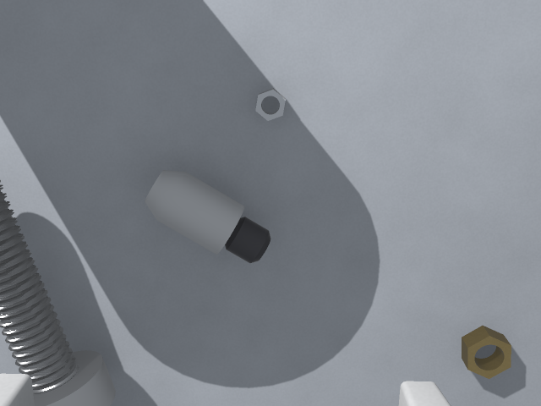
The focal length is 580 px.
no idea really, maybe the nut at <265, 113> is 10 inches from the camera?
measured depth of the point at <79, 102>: 8.2 inches
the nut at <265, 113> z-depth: 8 inches
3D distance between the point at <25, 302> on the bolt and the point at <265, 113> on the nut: 4.2 inches
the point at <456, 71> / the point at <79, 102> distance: 5.2 inches
